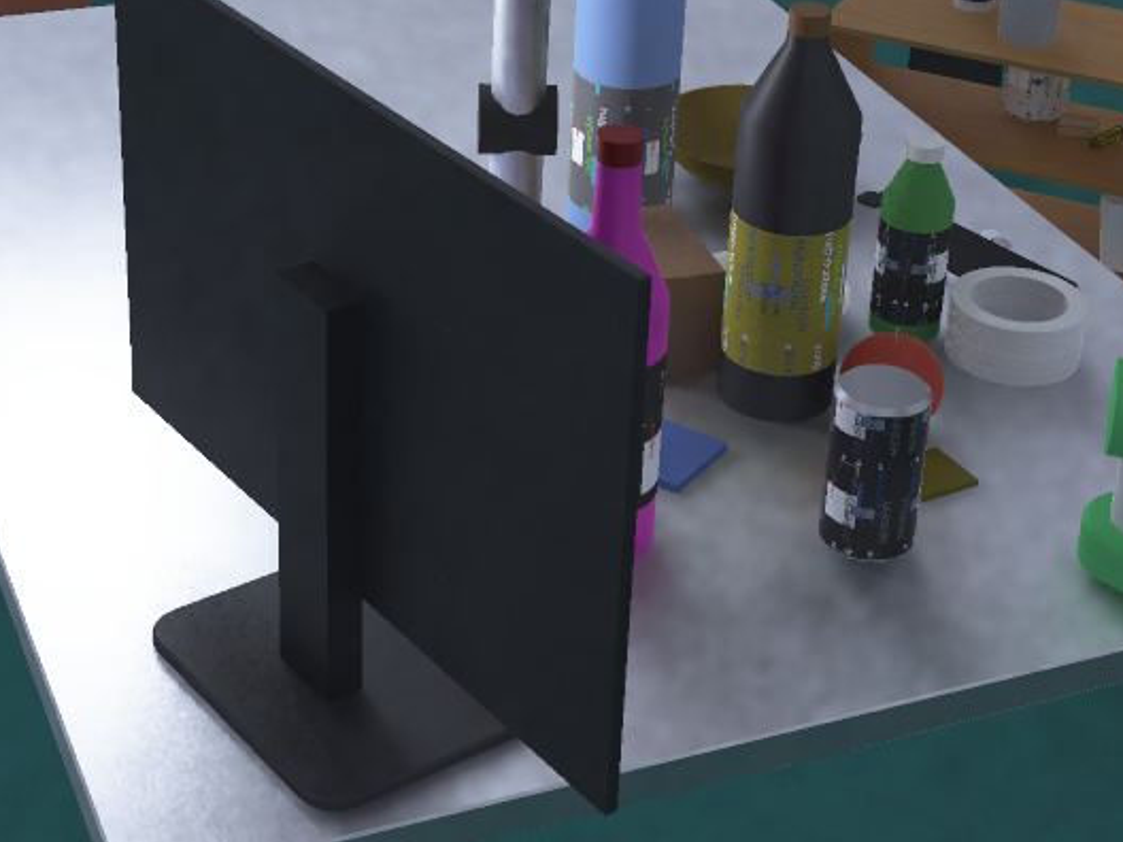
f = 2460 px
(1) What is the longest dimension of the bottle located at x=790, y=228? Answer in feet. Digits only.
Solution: 1
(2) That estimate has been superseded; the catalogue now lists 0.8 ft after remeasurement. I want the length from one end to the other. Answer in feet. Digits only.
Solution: 0.8
